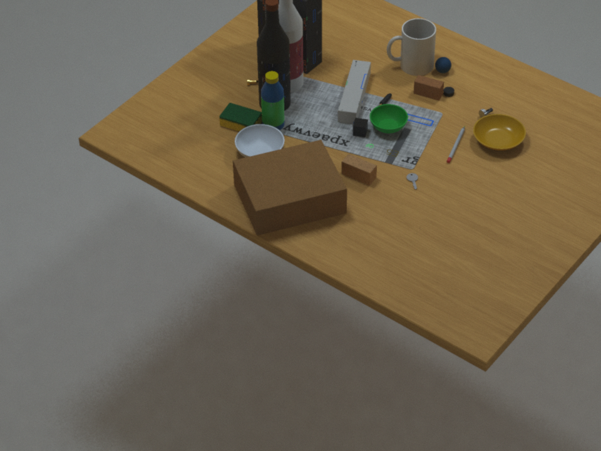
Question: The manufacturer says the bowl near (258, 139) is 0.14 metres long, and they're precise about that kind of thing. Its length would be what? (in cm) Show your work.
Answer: Physical size: about 14.0 cm (as stated)
No estimate is needed, so the answer is 14.0 cm.
